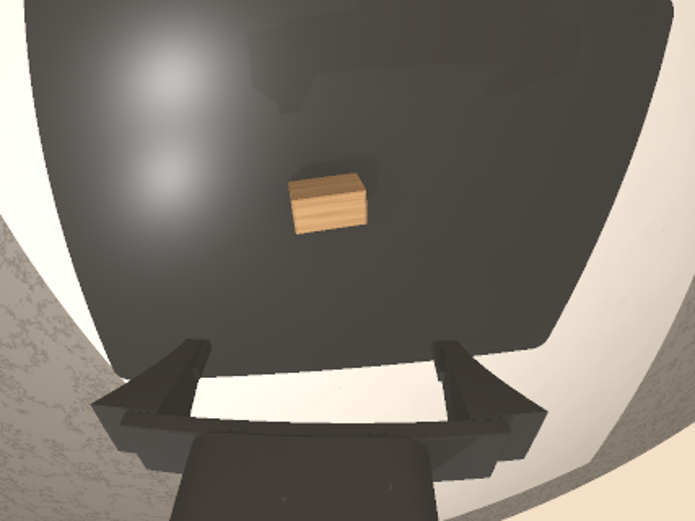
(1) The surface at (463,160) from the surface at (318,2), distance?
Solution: 13 centimetres
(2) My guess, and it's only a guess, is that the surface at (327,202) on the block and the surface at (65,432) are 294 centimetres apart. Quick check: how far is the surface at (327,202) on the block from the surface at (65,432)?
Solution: 190.7 centimetres
